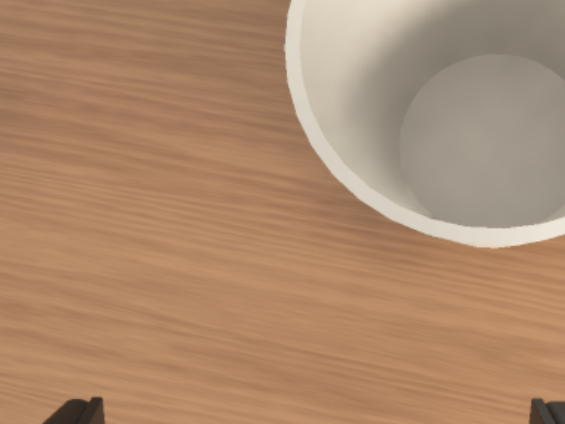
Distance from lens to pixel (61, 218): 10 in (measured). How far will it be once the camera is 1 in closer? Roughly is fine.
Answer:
That would be 9 in.
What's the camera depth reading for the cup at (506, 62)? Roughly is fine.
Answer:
9 in.
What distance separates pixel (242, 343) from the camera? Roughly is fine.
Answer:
Depth: 9 in.
